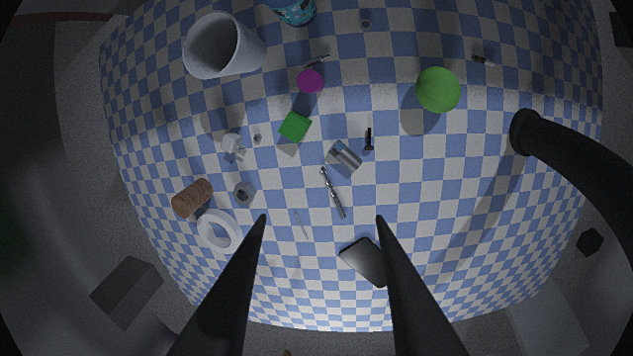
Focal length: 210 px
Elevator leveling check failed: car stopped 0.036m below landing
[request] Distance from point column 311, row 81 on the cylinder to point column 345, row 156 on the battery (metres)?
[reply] 0.121
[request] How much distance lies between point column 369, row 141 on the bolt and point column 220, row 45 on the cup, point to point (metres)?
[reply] 0.273
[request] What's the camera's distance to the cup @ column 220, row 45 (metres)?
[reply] 0.255
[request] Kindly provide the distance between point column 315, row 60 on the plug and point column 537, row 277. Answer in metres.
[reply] 0.907
